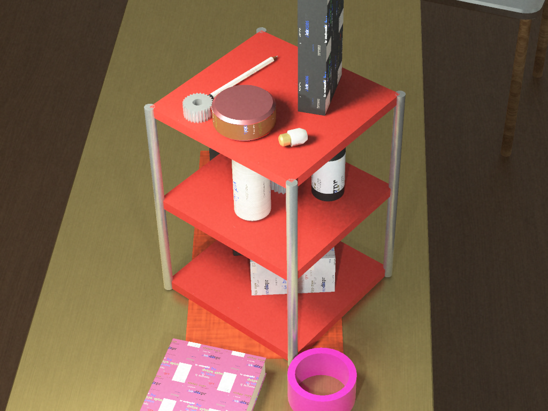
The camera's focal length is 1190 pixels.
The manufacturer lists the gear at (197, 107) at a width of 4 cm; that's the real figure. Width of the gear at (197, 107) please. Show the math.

Real size = 4.0 cm (given)
There's nothing to calculate: the width is 4.0 cm.
